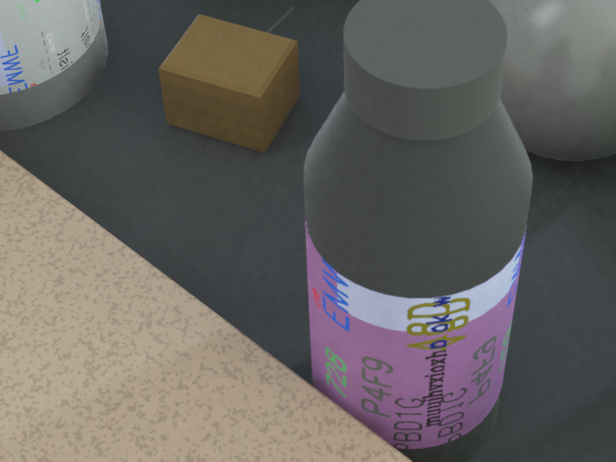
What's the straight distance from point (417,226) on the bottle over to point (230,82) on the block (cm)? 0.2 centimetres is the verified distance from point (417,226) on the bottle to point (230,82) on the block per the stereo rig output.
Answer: About 14 centimetres, going by the photo. Is 0.2 centimetres a typo?
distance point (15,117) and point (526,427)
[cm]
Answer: Around 18 centimetres
